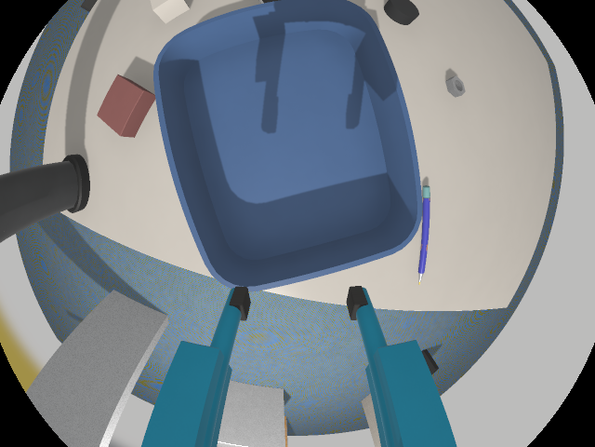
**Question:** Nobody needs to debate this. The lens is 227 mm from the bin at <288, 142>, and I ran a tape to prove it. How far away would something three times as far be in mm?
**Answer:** 681 mm.

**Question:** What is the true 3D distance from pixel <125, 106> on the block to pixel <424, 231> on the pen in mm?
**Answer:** 472 mm.

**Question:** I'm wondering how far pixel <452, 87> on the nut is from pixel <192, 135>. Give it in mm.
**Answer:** 398 mm.

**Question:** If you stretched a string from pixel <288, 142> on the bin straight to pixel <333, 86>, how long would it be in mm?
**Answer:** 95 mm.

